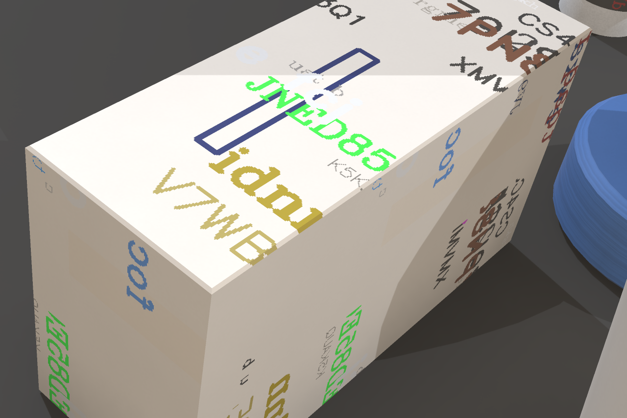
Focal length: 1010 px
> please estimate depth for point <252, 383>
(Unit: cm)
Estimated at 26.3 cm.
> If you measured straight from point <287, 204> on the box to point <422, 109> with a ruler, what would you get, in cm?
They're about 5.8 cm apart.
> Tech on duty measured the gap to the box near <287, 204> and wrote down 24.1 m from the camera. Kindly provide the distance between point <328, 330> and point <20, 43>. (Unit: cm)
Close to 22.5 cm.
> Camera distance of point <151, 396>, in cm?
Close to 25.9 cm.
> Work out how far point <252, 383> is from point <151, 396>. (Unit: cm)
They're about 2.6 cm apart.
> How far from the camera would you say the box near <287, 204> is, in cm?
I think there's been a mix-up: it looks like 24.1 cm, not 24.1 m.
